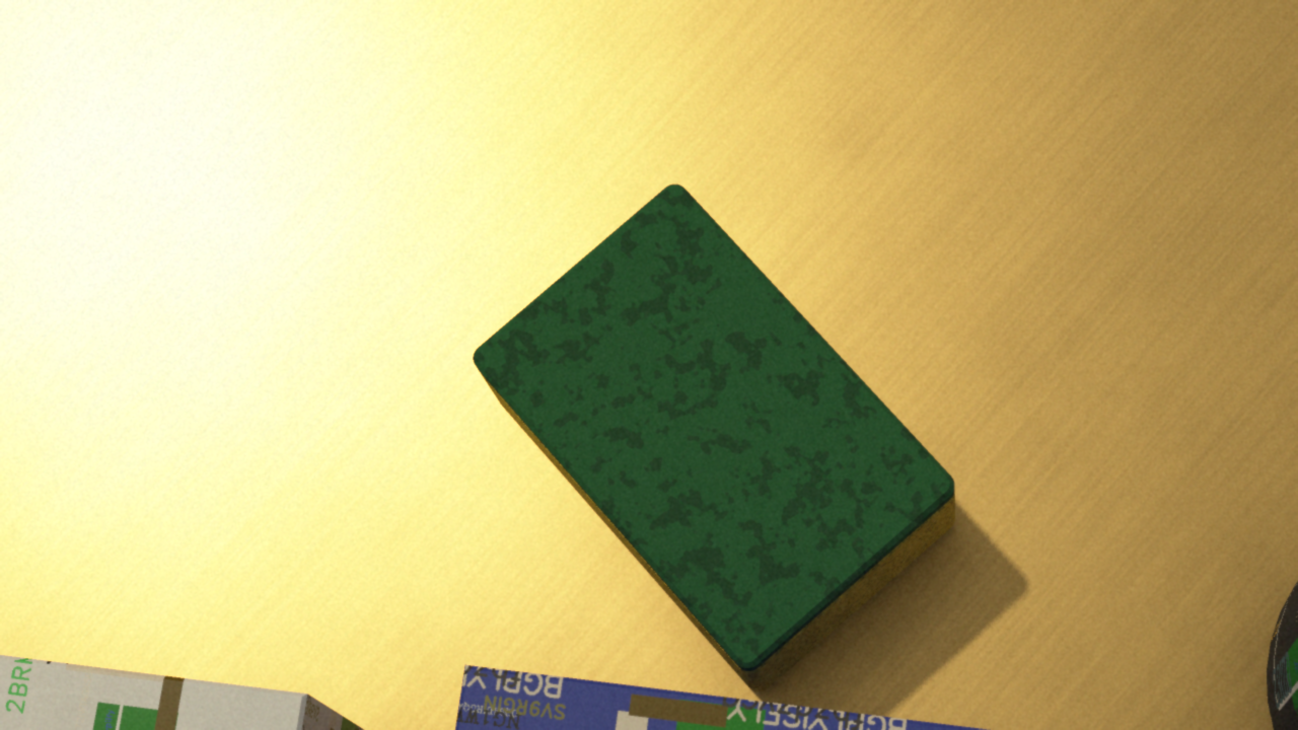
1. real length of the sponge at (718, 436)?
about 9.3 cm
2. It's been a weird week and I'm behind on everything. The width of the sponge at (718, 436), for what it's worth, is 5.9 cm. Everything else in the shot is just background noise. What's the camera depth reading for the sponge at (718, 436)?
about 58.8 cm
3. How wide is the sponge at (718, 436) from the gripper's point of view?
5.9 cm
